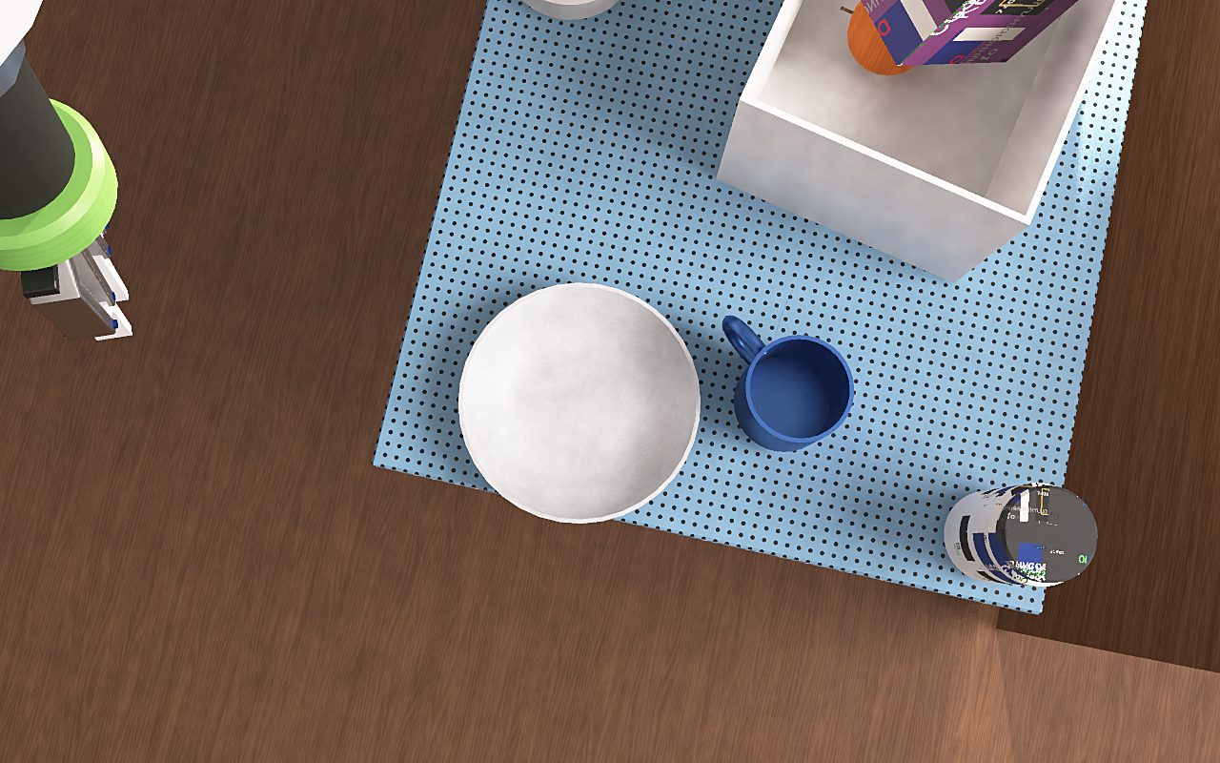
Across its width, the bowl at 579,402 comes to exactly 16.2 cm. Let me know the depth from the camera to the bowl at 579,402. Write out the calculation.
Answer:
Actual size: about 16.2 cm, as given
Edges: (494, 488), (665, 317)
Apparent size = sqrt((665 - 494)^2 + (488 - 317)^2) = 242 px
Focal length: about 1230 px
Depth = focal length * actual size / apparent size = 1230 * 16.2 / 242 = 82.3 cm
